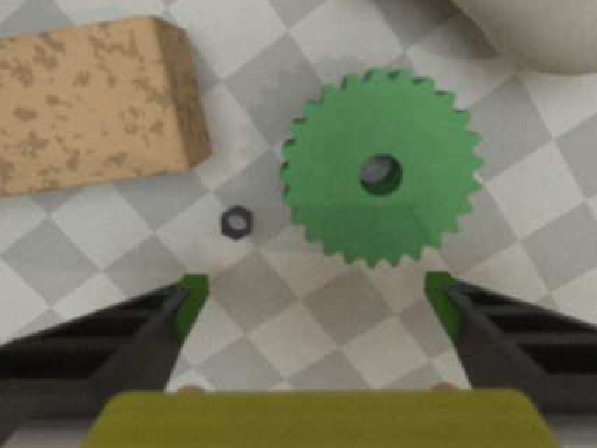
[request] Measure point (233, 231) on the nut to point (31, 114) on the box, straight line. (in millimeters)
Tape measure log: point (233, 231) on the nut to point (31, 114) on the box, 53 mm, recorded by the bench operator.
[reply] 53 mm.
